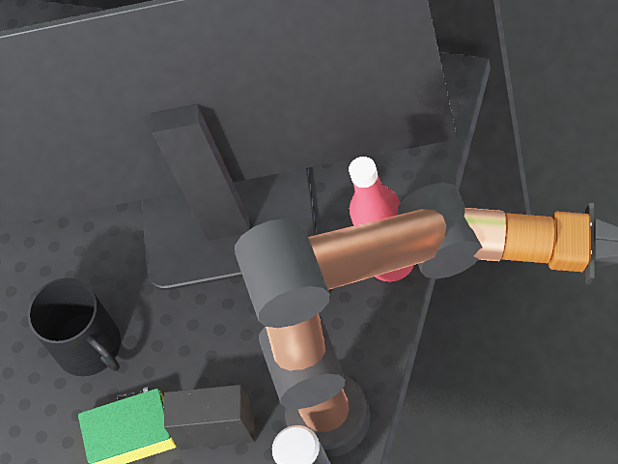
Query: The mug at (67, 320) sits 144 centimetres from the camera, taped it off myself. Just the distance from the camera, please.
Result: 144 centimetres
